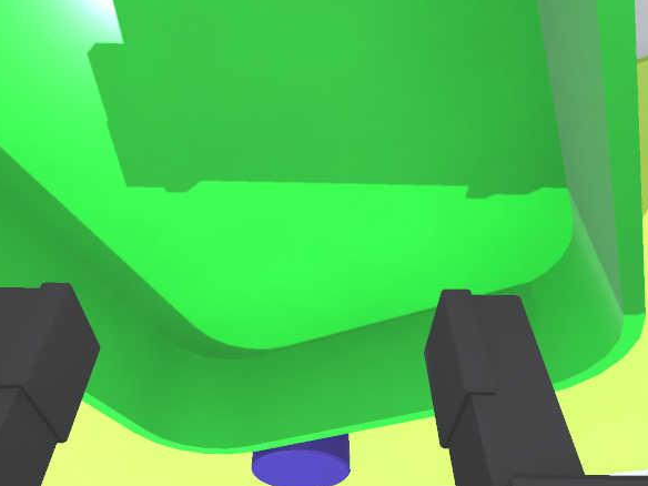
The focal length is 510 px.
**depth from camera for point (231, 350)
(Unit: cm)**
18.4 cm

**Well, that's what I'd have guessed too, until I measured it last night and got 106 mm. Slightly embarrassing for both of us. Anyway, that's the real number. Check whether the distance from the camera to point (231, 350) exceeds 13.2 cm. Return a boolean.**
false

